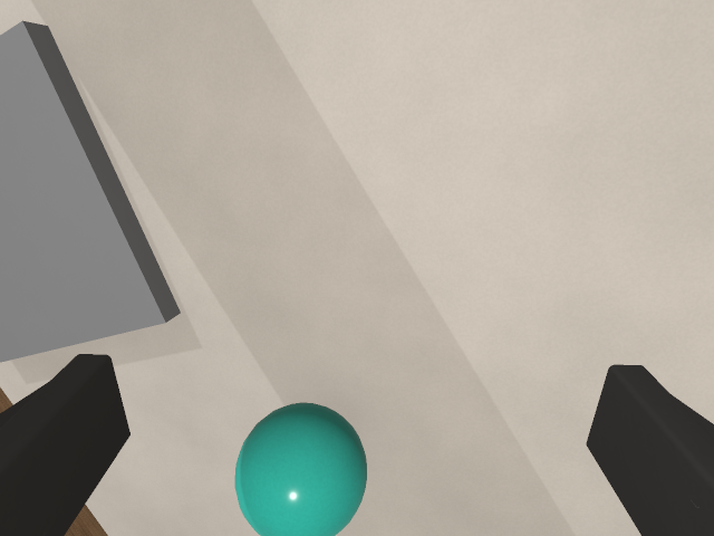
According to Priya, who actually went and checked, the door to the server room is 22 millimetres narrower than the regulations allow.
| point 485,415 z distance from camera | 142 millimetres. |
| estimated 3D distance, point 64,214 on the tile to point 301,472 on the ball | 118 millimetres. |
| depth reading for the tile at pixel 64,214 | 150 millimetres. |
